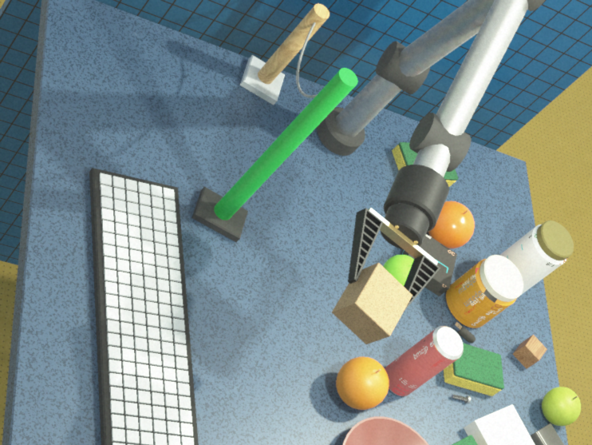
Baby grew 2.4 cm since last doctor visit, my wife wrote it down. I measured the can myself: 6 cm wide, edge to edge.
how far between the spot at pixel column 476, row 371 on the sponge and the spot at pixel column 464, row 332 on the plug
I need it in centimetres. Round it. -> 9
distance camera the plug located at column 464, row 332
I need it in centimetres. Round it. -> 249
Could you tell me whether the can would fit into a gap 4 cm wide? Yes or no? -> no
